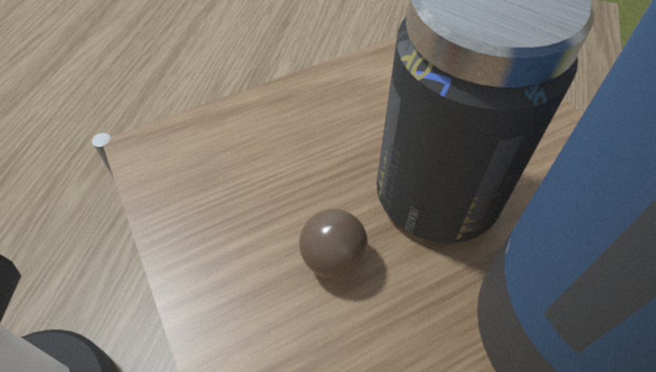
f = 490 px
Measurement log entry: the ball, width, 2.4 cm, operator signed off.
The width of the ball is 2.4 cm.
